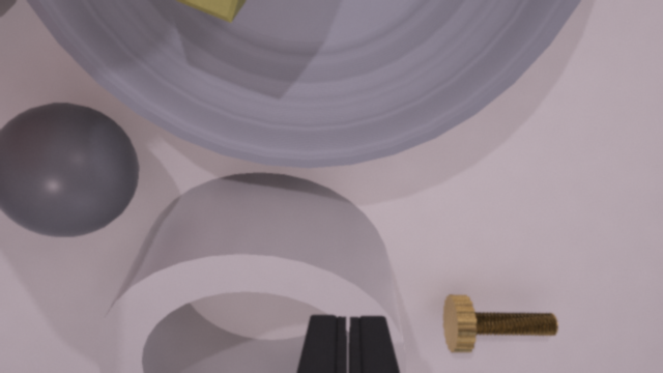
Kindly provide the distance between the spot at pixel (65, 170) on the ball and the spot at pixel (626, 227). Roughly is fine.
21 cm.

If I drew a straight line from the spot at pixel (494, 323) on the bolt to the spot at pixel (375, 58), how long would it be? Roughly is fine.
12 cm.

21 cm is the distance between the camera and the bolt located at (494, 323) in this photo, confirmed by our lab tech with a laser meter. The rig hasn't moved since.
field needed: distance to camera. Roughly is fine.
21 cm.

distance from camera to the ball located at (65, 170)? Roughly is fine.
14 cm.

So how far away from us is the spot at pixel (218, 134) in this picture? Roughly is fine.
15 cm.

